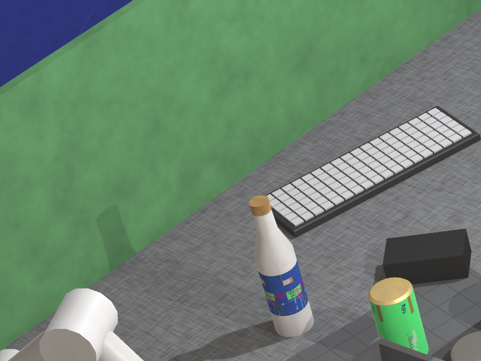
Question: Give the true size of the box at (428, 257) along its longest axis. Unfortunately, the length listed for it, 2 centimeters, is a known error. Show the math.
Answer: Distance from the camera ≈ 438.2 cm
Opposite edges: (383, 263), (471, 252)
Span in the image = √((471 − 383)² + (263 − 252)²) = 89 px
Focal length ≈ 2890 px
Actual span = distance from the camera × span in the image ÷ focal length = 438.2 × 89 ÷ 2890 = 13.5 cm
